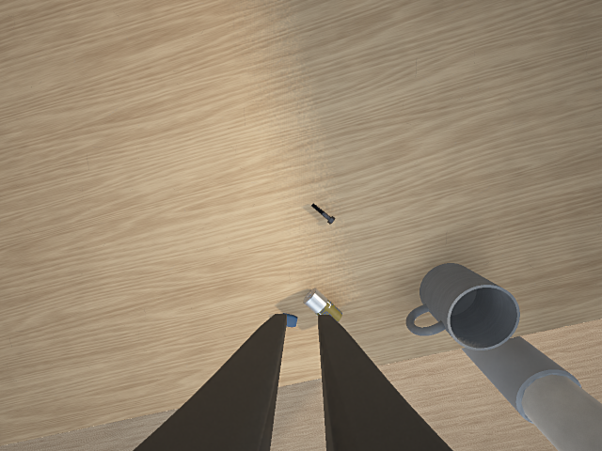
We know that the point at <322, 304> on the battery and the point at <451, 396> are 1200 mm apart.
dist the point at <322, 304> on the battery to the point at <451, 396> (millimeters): 1200
